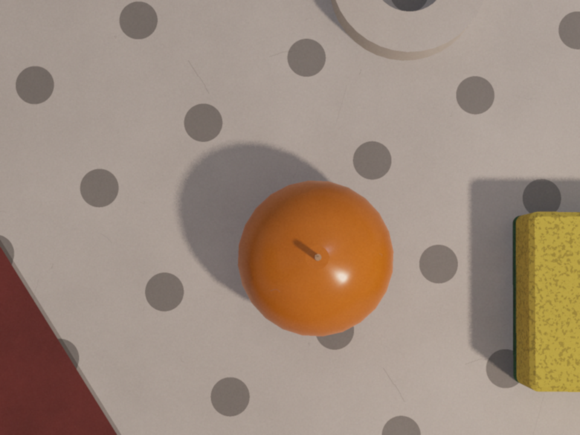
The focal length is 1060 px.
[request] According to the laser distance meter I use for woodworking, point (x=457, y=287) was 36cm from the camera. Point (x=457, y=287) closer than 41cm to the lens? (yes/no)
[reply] Yes.
